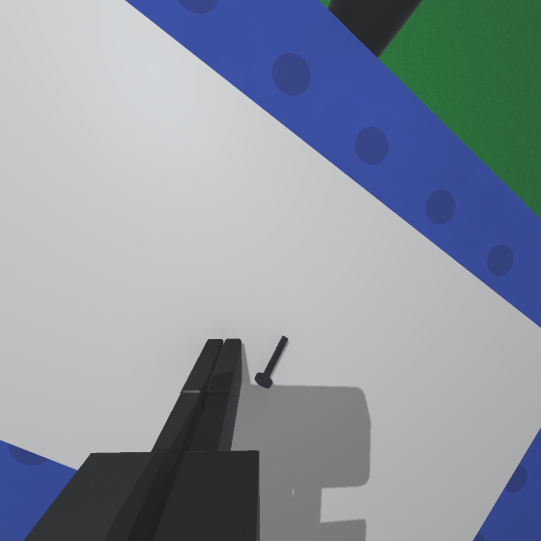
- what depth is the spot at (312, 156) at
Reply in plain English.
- It's roughly 0.13 meters from the lens.
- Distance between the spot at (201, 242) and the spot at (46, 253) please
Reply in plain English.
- Just about 0.07 meters.
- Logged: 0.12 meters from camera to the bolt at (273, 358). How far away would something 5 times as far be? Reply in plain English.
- It works out to 0.6 meters.
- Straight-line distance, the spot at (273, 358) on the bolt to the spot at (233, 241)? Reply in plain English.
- It comes to 0.06 meters.
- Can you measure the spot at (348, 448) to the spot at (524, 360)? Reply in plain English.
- 0.13 meters
